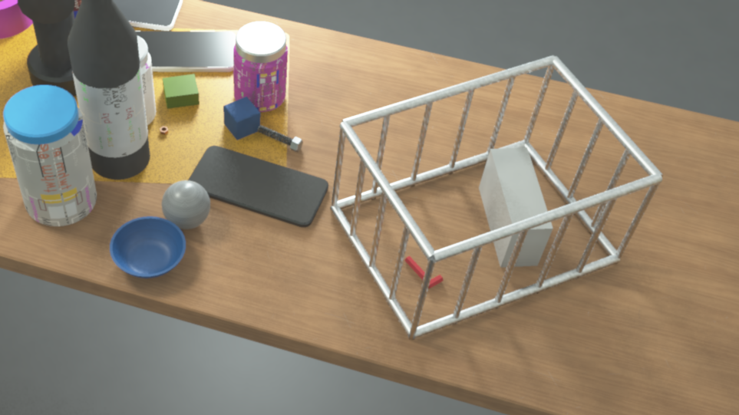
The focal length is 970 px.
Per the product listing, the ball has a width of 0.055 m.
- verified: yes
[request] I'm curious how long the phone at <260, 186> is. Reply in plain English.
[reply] 0.16 m end to end.
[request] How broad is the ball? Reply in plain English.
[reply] Based on your figure, 0.055 m.
